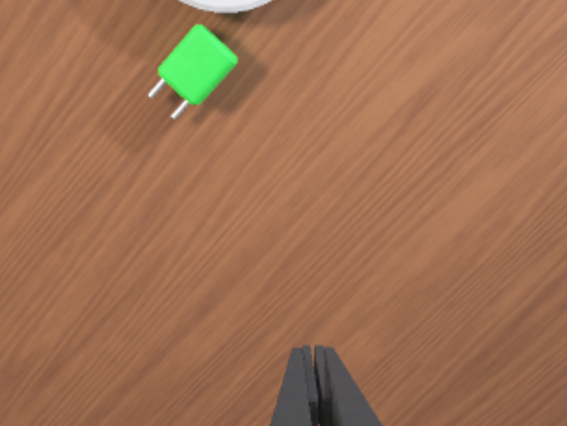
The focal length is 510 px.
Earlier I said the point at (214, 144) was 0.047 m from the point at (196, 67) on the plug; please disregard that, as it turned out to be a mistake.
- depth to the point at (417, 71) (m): 0.326
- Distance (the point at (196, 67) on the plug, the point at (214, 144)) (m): 0.056
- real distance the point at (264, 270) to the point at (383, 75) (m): 0.155
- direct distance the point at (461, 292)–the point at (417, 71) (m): 0.159
